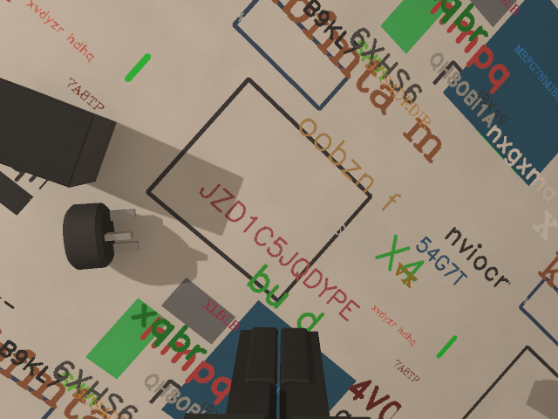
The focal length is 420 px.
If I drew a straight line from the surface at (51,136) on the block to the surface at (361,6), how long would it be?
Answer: It comes to 21.9 cm.
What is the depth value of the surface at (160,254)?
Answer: It's 29.4 cm away.
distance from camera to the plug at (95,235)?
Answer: Around 25 cm.
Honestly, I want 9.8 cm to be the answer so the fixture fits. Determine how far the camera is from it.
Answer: 25 cm, roughly.
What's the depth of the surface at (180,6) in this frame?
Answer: The depth is 27.5 cm.
